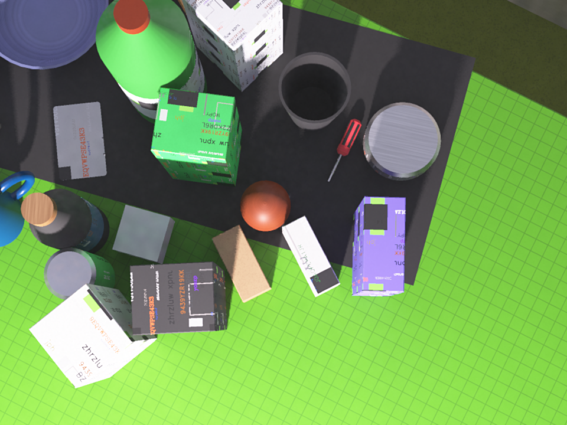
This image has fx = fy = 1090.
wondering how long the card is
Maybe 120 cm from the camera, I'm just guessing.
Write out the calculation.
Distance ≈ 124.7 cm
Edges: (76, 103), (83, 177)
Size in pixels = √((83 - 76)² + (177 - 103)²) = 74 px
Actual size = distance · size in pixels / focal length = 124.7 · 74 / 1090 = 8.5 cm
